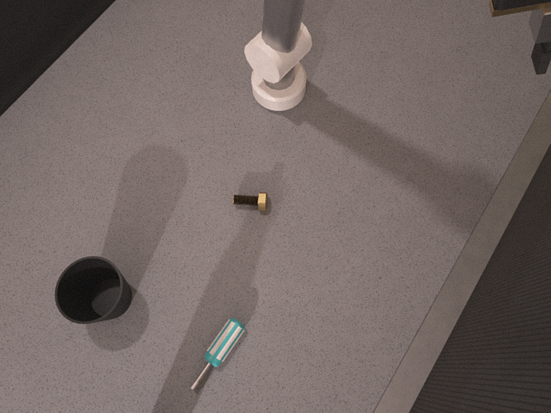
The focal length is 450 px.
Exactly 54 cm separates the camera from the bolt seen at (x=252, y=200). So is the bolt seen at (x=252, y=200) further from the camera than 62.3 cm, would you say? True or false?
false
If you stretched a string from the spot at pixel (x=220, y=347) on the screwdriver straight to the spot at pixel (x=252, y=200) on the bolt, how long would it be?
approx. 17.2 cm
